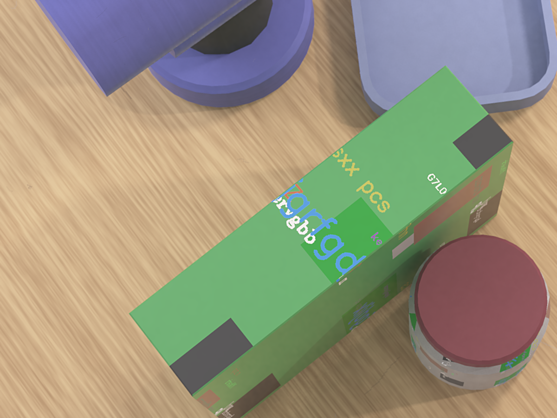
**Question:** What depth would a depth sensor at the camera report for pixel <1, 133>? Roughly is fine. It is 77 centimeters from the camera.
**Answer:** 77 centimeters

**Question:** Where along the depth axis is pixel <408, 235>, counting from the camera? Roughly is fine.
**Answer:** 62 centimeters

